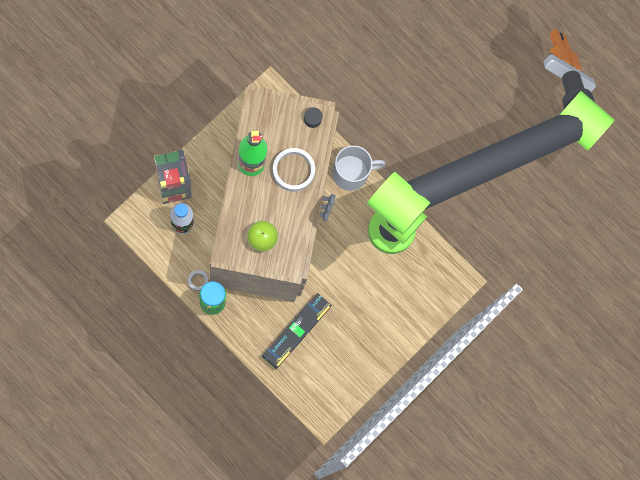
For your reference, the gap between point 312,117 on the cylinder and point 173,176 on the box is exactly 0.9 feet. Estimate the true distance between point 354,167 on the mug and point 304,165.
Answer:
0.8 feet
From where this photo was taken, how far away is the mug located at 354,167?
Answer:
9.6 feet
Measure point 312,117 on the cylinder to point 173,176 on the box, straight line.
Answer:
0.9 feet
